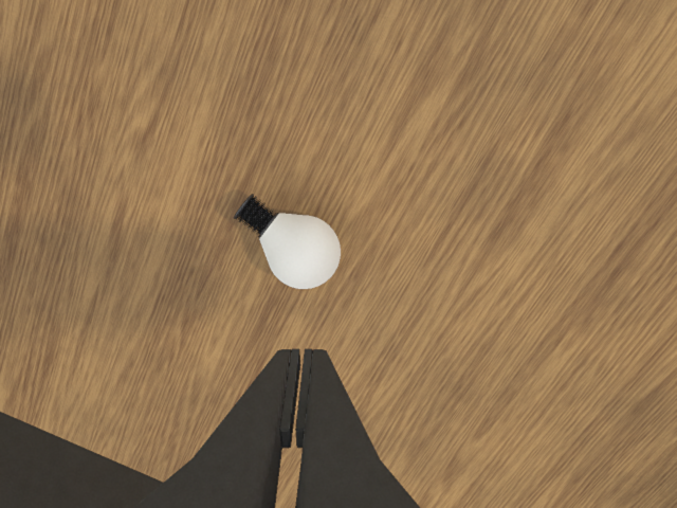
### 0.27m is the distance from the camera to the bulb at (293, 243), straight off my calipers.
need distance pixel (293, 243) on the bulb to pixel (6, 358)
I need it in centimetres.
27.4 cm

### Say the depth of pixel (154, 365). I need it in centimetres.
36 cm

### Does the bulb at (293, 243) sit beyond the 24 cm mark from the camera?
yes

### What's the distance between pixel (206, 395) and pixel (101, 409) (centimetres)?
9.3 cm

